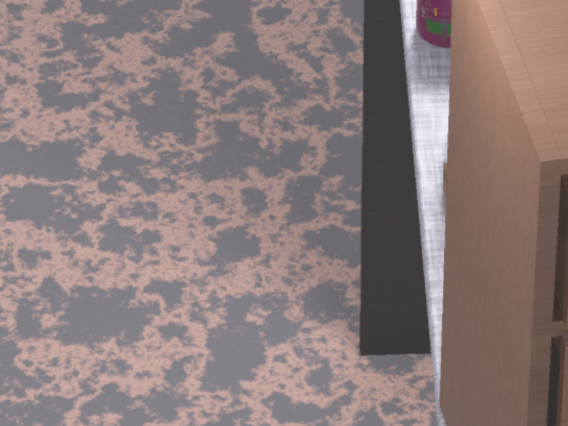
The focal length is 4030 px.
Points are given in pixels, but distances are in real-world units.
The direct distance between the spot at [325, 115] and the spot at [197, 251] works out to 1 foot.
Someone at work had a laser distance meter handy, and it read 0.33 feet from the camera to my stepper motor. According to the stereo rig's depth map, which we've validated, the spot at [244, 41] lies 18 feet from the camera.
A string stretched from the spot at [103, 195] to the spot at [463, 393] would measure 6 feet.
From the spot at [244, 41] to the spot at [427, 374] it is 2 feet.
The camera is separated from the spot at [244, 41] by 18 feet.
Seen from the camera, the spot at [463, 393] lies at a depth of 11 feet.
